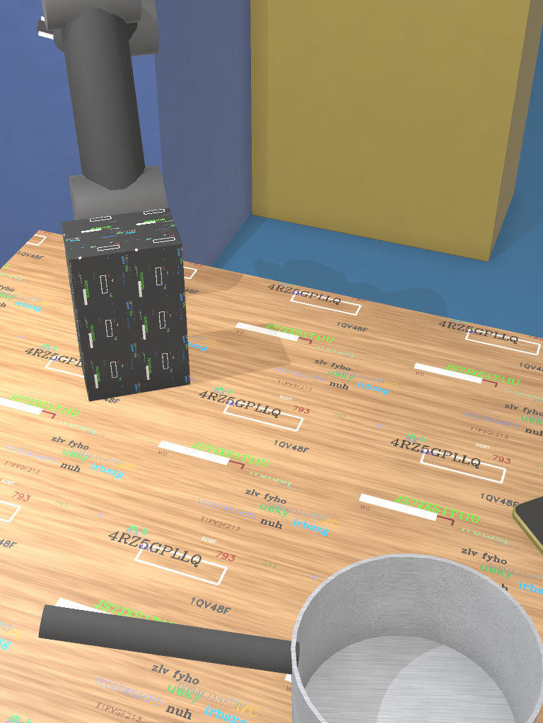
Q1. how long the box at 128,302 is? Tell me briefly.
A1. That's around 179 millimetres.

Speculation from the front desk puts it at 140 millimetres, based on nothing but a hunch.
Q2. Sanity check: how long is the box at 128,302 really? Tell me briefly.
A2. 179 millimetres, roughly.

